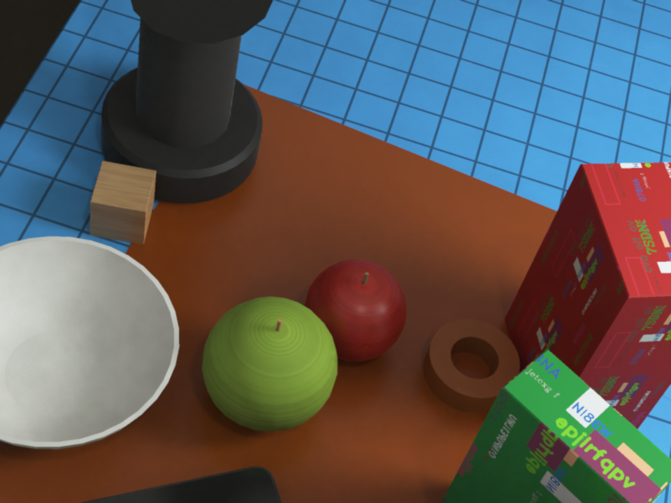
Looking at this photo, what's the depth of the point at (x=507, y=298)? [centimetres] around 85.8 cm
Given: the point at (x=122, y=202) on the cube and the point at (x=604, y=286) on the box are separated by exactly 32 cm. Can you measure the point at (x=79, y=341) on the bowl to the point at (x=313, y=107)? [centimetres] around 27.6 cm
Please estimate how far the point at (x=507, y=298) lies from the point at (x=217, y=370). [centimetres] around 23.8 cm
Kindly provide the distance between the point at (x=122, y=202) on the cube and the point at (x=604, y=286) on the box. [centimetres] 32 cm
